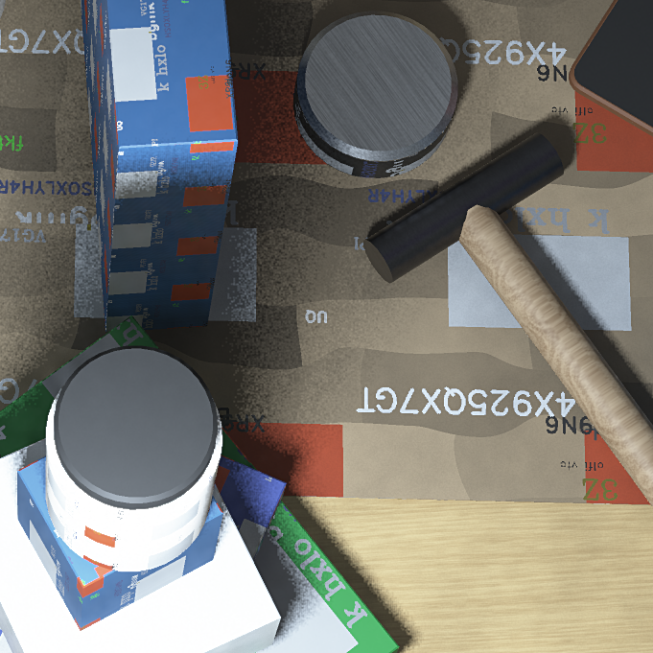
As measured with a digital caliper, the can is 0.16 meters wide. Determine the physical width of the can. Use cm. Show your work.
Actual span = 16.0 cm (from the question)
Answer: 16.0 cm
